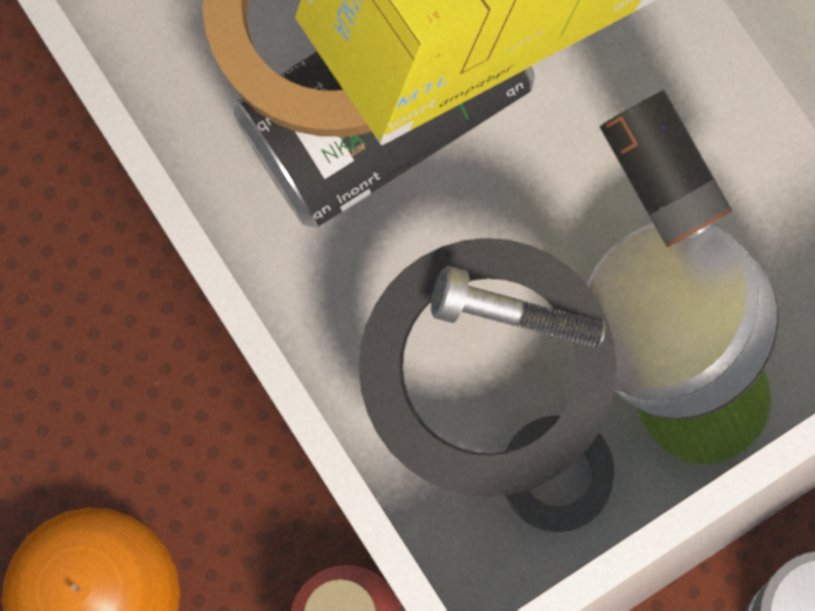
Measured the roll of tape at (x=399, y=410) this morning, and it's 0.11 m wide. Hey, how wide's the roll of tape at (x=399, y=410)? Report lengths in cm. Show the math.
Real size = 11.0 cm (as stated)
So the width is 11.0 cm.
